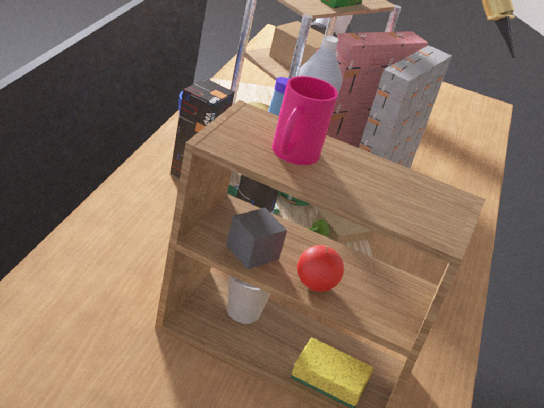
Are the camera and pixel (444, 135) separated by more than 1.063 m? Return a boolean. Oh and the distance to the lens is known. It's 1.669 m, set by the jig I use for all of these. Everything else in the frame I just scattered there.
True.
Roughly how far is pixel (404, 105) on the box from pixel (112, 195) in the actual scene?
0.497 m.
